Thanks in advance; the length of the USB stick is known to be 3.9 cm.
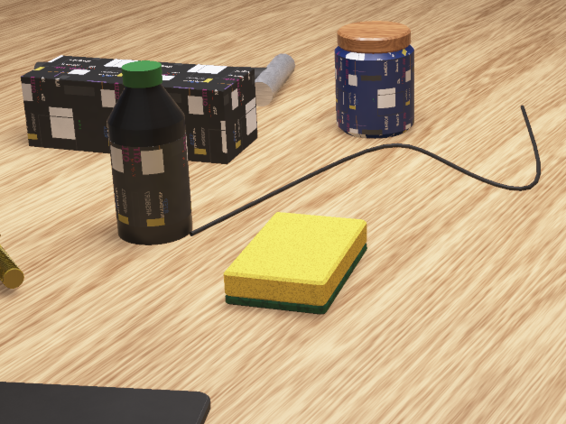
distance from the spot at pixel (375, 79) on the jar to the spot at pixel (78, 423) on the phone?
53.5 cm
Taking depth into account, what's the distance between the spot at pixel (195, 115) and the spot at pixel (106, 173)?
9.6 cm
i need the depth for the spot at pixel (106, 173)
112.1 cm
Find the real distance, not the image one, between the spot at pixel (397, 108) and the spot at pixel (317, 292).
36.8 cm
